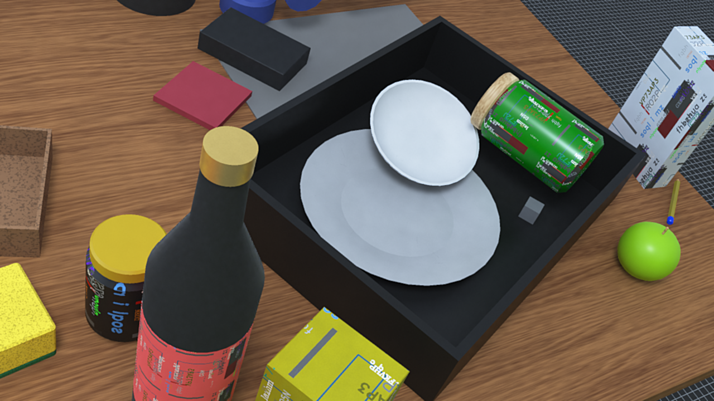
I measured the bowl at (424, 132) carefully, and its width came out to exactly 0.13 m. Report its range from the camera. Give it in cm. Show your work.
Physical size = 13.0 cm, as given
Opposite edges: (382, 91), (466, 174)
Size in the image = √((466 − 382)² + (174 − 91)²) = 118 px
Focal length ≈ 810 px
Depth = focal length × physical size ÷ size in the image = 810 × 13.0 ÷ 118 = 89.2 cm
